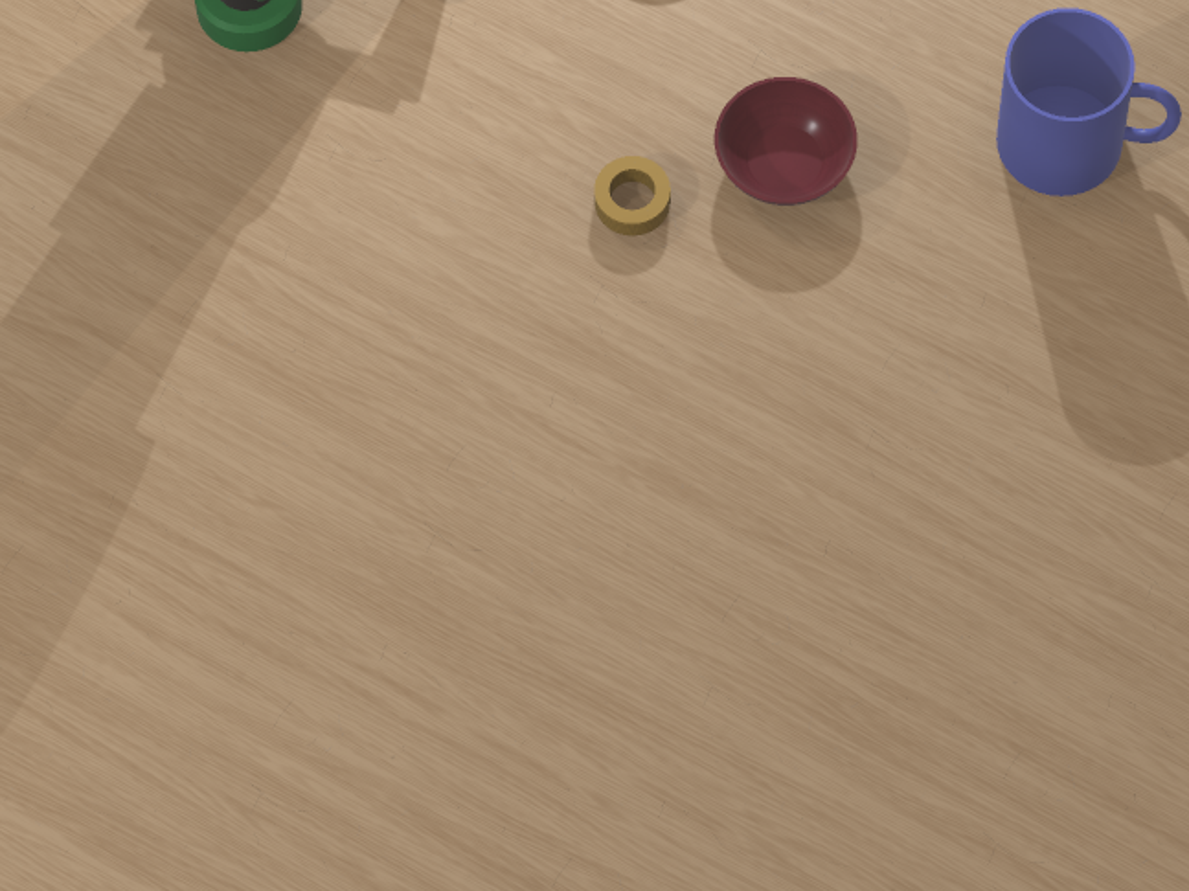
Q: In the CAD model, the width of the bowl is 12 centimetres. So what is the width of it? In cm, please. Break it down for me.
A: True size ≈ 12.0 cm (given)
There's nothing to calculate: the width is 12.0 cm.
